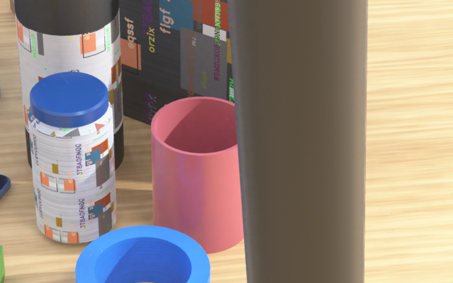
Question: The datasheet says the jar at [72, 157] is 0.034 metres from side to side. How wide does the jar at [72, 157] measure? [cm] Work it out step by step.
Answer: Real size ≈ 3.4 cm (your figure)
There's nothing to calculate: the width is 3.4 cm.
